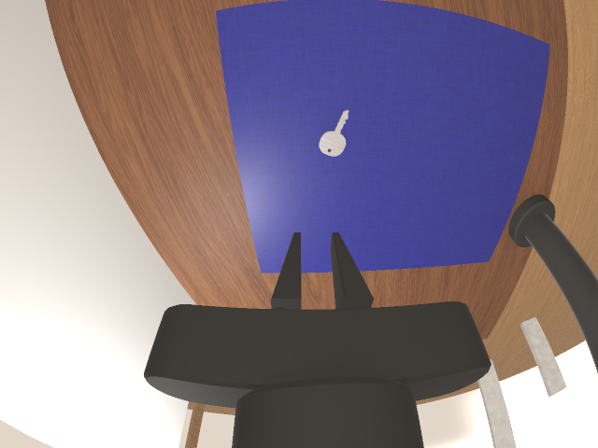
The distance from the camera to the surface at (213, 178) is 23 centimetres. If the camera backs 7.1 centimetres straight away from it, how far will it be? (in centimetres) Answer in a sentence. That comes to 30.1 centimetres.
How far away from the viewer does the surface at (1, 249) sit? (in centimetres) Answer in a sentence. The depth is 17.7 centimetres.
